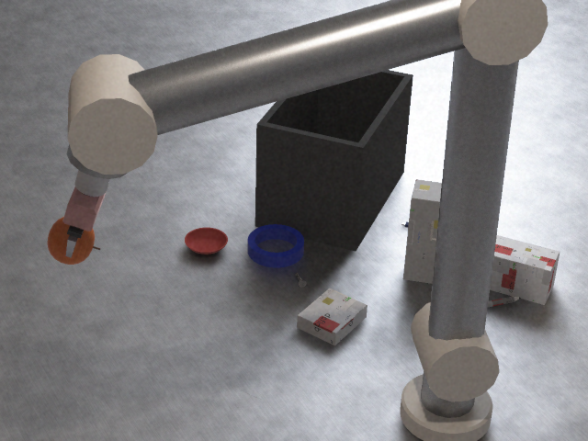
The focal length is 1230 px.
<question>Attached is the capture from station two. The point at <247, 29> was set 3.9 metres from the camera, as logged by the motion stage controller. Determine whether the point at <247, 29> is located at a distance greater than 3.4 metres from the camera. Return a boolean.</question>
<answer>true</answer>
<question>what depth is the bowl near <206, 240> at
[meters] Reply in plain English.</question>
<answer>The depth is 2.93 metres.</answer>
